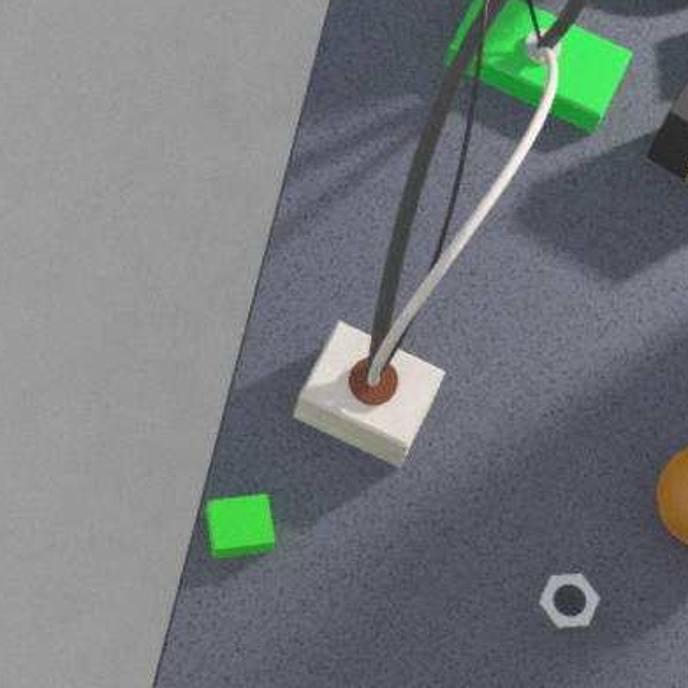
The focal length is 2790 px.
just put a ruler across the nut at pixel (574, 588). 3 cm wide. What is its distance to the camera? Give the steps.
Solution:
Actual size ≈ 3.0 cm (as stated)
Edge pixels: (542, 593), (592, 615)
Size in pixels = √((592 − 542)² + (615 − 593)²) = 55 px
Distance from the camera = focal length × actual size / size in pixels = 2790 × 3.0 / 55 = 152.2 cm
